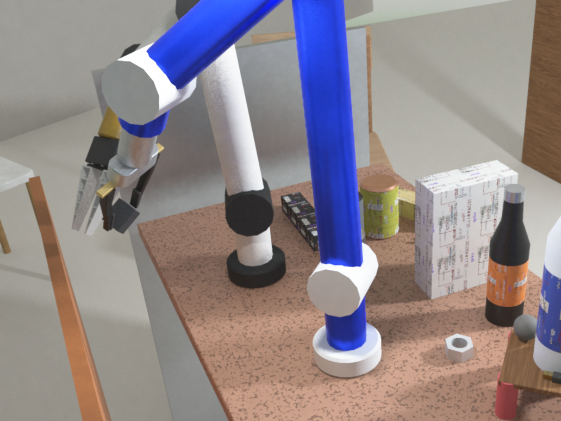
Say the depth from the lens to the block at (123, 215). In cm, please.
Approximately 104.5 cm.
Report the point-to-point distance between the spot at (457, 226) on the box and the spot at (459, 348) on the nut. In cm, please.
Approximately 20.5 cm.
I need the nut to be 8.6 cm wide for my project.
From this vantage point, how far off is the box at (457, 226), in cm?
Approximately 111.4 cm.
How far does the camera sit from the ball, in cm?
Approximately 94.4 cm.
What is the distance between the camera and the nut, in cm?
Approximately 102.2 cm.
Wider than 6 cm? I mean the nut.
No.
